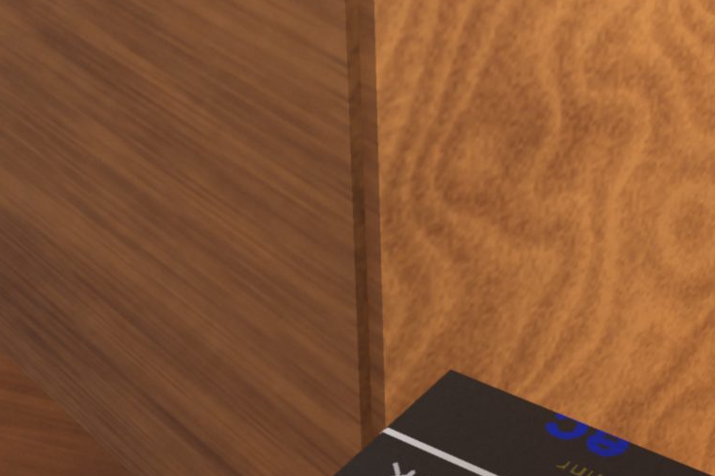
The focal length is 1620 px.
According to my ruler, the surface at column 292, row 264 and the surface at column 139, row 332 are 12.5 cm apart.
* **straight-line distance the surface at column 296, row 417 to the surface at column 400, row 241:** 8.9 cm
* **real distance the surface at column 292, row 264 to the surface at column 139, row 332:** 12.5 cm
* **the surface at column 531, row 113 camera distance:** 45.5 cm
